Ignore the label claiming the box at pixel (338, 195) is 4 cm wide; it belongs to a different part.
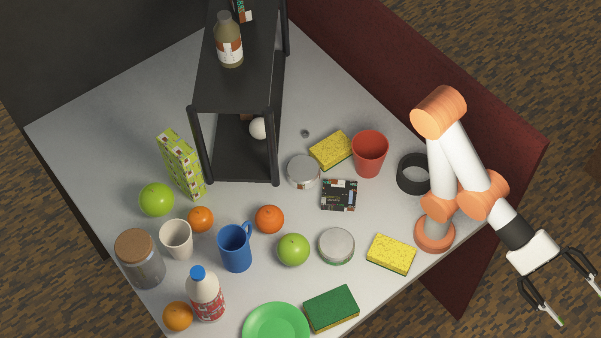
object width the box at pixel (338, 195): 8 cm
